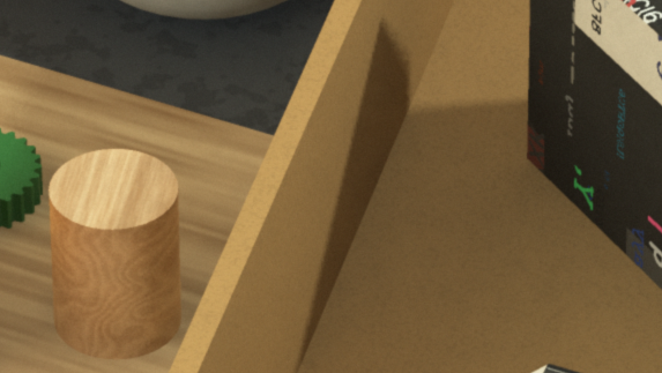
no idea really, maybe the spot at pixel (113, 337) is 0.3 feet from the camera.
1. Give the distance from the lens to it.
5.4 feet.
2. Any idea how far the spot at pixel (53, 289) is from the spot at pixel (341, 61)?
0.3 feet.
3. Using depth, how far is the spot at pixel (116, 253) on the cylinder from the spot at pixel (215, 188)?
0.3 feet.
